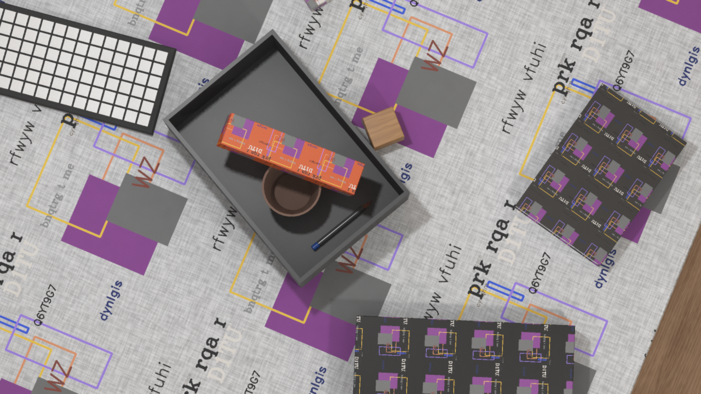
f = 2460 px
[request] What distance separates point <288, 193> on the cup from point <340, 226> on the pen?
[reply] 0.09 m
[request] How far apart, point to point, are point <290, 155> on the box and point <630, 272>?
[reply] 0.53 m
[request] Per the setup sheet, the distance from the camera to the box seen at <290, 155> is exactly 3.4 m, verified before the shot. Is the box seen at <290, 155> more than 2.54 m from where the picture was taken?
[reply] Yes
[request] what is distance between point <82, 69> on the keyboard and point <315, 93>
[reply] 0.34 m
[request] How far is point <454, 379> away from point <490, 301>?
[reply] 0.14 m
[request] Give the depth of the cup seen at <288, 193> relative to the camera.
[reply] 3.52 m
